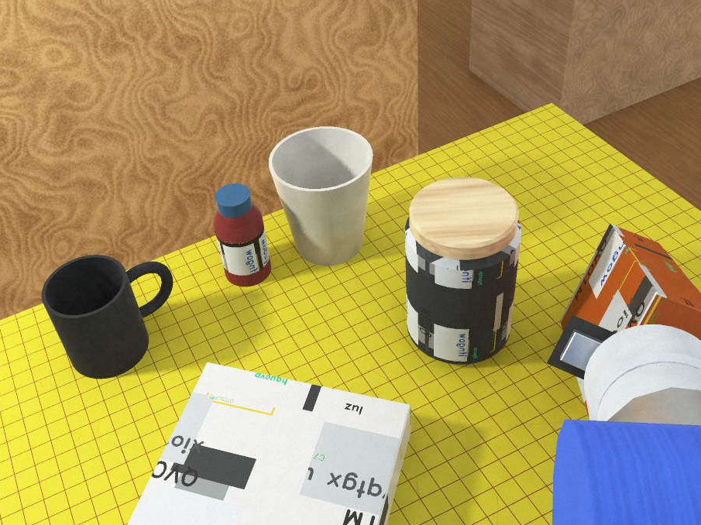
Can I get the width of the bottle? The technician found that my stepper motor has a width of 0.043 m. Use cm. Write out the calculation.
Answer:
Depth ~ 69.5 cm
Opposite edges: (217, 239), (264, 230)
Apparent size = sqrt((264 - 217)**2 + (239 - 230)**2) = 48 px
Focal length ~ 810 px
Actual size = depth * apparent size / focal length = 69.5 * 48 / 810 = 4.1 cm
